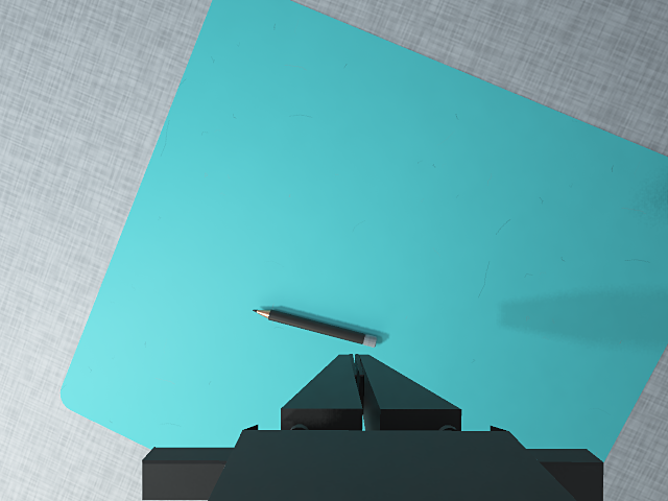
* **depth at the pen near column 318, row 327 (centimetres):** 28
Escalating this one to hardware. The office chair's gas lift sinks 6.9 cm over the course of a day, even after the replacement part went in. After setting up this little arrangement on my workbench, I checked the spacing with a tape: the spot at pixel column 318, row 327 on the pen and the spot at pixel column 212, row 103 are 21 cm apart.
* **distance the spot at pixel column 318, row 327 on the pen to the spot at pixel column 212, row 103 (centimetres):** 21
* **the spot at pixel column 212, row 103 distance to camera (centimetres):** 28
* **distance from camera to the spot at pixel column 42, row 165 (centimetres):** 30
